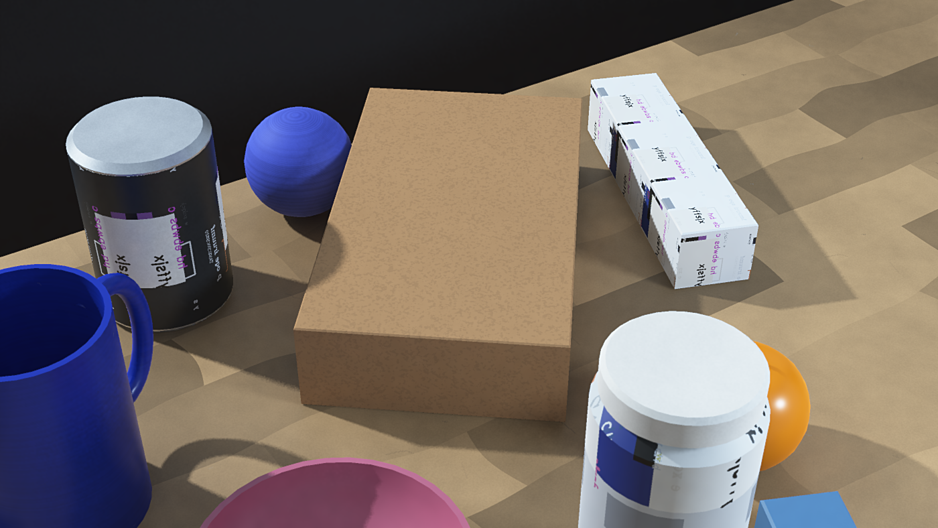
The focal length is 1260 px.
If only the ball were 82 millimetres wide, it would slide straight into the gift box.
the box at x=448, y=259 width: 135 millimetres
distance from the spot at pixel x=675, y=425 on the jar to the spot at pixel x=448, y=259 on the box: 246 millimetres
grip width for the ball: 59 millimetres
